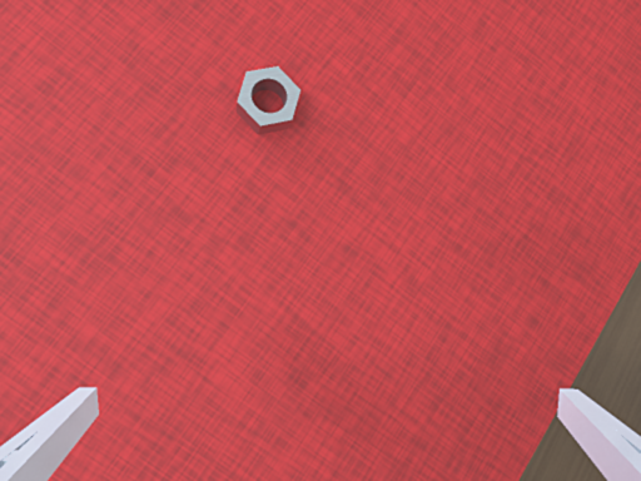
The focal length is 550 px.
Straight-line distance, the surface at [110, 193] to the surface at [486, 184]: 18.1cm.
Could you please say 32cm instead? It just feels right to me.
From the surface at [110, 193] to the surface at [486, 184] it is 18.1cm.
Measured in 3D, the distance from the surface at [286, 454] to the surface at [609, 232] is 20cm.
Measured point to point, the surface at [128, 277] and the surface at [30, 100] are 8.9cm apart.
